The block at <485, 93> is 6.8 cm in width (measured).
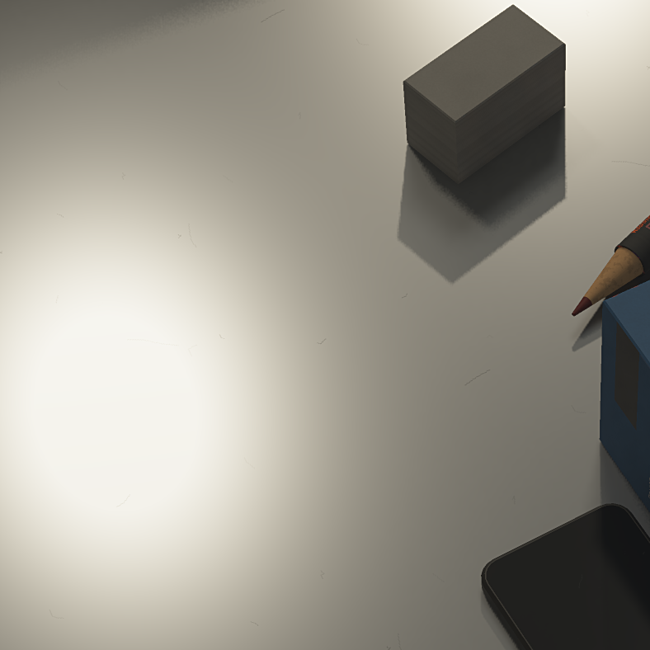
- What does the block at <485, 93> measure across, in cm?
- 6.8 cm.
